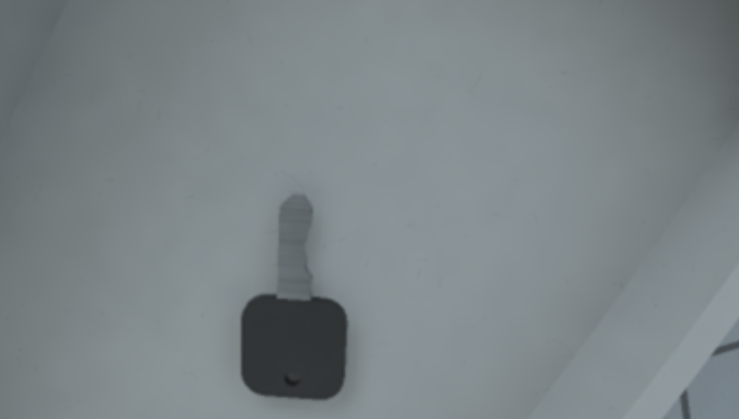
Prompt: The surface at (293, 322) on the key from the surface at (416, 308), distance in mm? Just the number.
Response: 31

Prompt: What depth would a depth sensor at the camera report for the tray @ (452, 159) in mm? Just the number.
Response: 186

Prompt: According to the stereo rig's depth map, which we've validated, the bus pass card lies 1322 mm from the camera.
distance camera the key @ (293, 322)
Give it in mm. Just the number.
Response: 193

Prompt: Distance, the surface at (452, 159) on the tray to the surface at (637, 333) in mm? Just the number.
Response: 59

